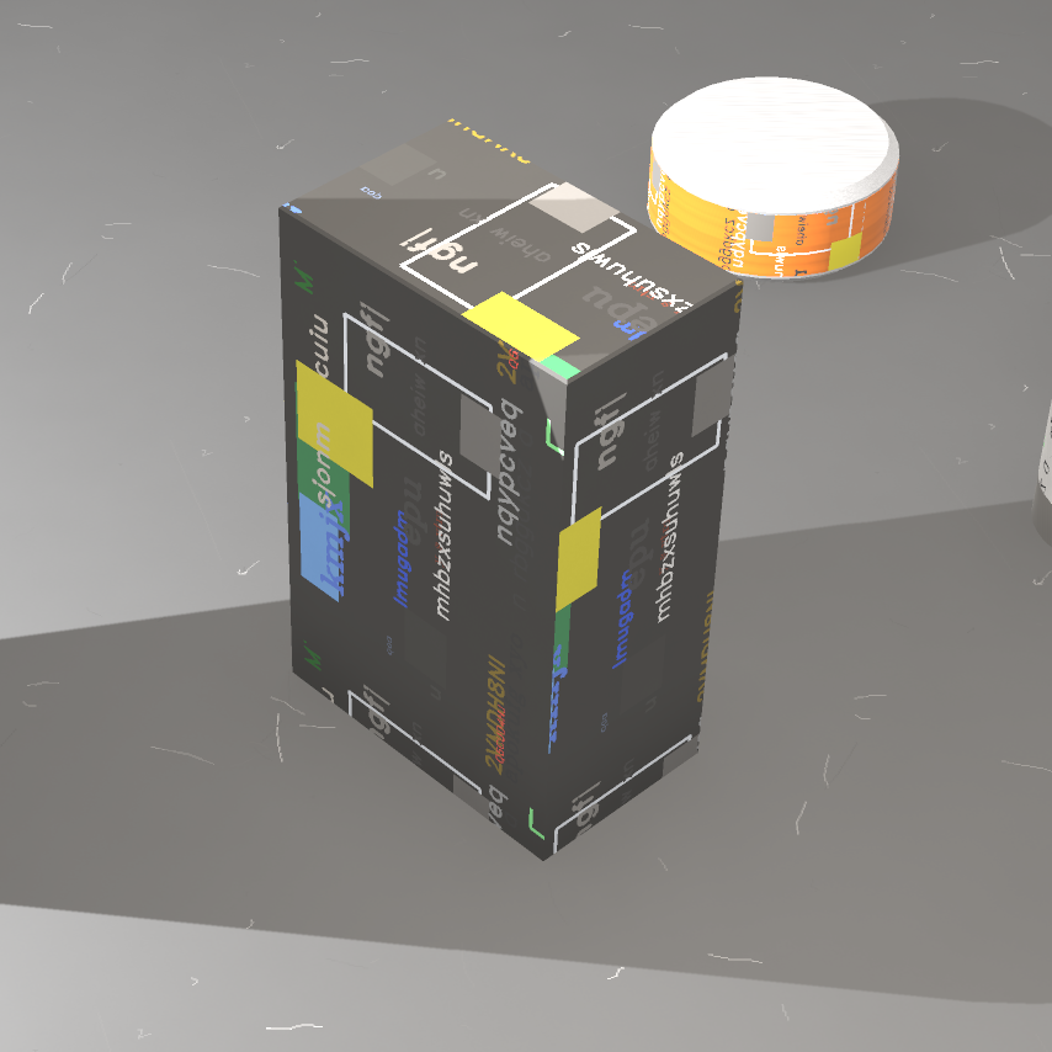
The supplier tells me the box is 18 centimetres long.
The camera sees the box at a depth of 71.3 centimetres.
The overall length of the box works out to 18 centimetres.
